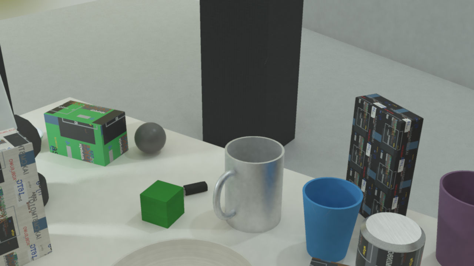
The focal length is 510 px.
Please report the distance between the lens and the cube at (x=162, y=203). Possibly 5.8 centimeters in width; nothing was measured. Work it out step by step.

Real size ≈ 6.8 cm
Edge pixels: (140, 197), (184, 210)
Apparent size = √((184 - 140)² + (210 - 197)²) = 46 px
Distance = focal length × real size / apparent size = 510 × 6.8 / 46 = 75.4 cm
